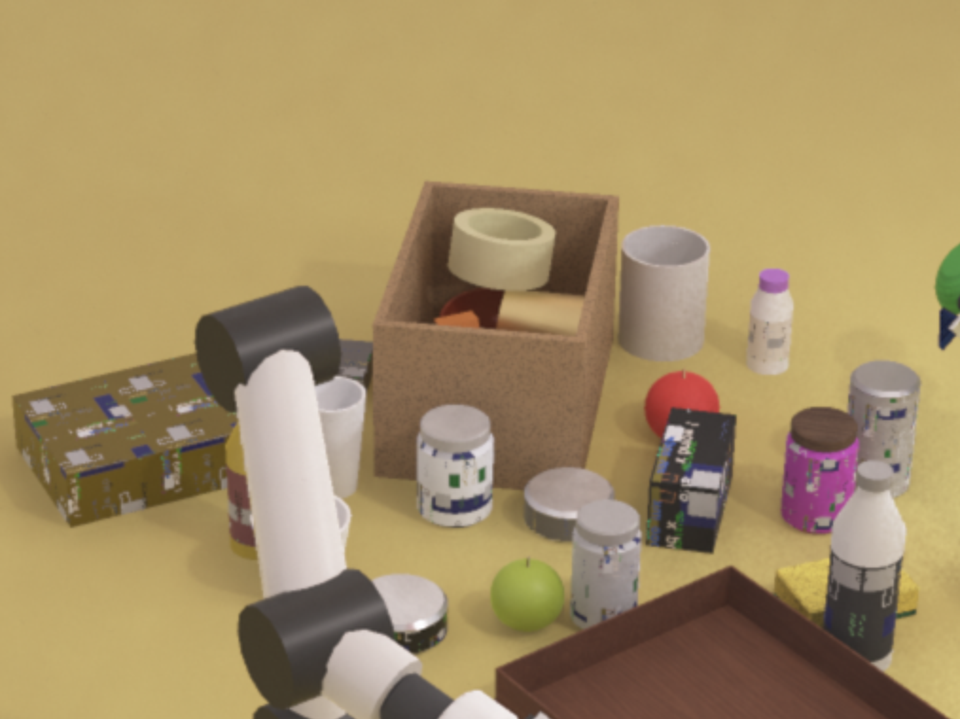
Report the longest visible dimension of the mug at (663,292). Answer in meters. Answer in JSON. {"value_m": 0.14}
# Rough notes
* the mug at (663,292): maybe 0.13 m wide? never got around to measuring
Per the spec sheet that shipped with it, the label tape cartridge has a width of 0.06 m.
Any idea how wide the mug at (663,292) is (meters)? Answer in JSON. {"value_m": 0.09}
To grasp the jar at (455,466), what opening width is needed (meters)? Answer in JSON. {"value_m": 0.07}
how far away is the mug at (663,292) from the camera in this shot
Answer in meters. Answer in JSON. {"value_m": 2.87}
